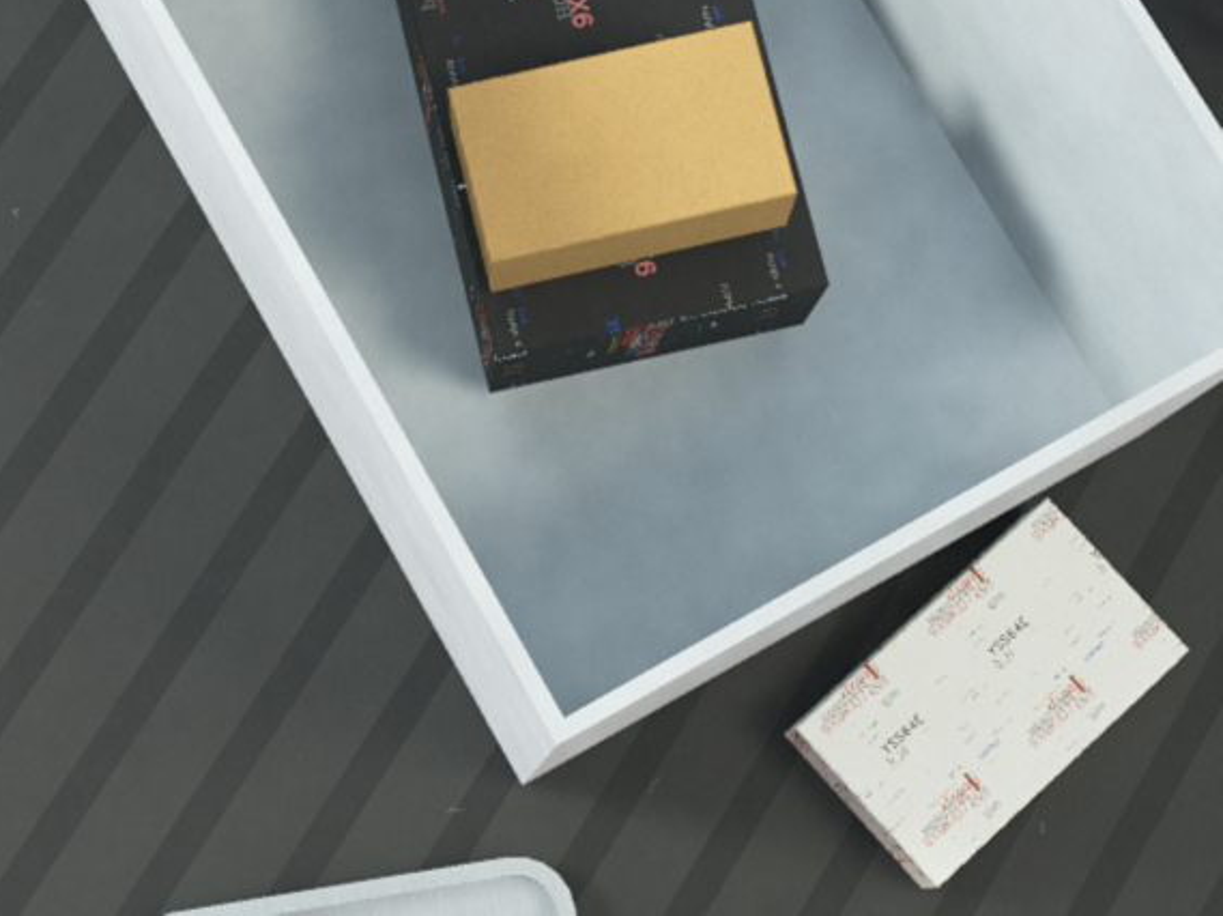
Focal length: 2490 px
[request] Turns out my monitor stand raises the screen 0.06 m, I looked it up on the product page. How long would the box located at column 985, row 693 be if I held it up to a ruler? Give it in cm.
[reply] 14.4 cm or so.
